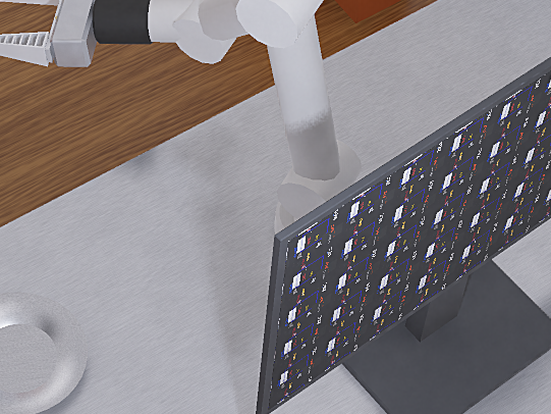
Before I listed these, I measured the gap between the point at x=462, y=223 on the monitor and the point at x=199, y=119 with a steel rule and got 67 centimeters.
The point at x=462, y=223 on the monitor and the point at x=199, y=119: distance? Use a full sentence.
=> Taking depth into account, the point at x=462, y=223 on the monitor and the point at x=199, y=119 are 67 centimeters apart.
